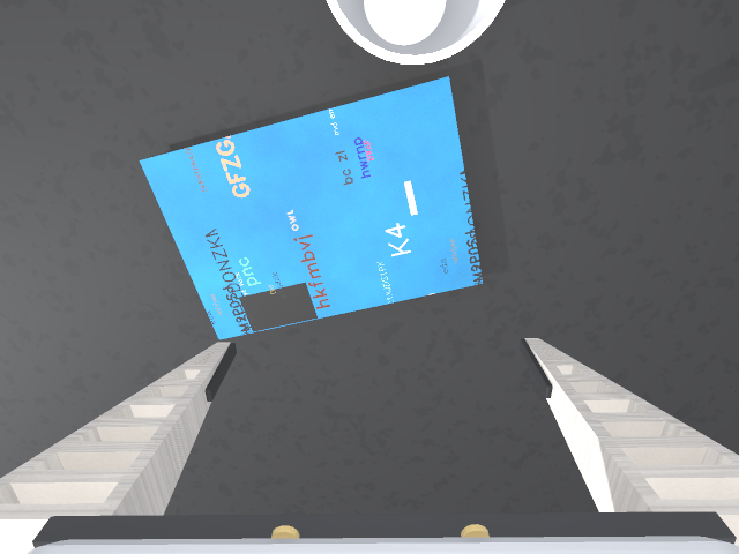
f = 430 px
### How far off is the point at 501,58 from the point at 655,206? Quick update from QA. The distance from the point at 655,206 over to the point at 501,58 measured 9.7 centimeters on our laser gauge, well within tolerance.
9.7 centimeters.

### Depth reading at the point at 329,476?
Around 26.5 centimeters.

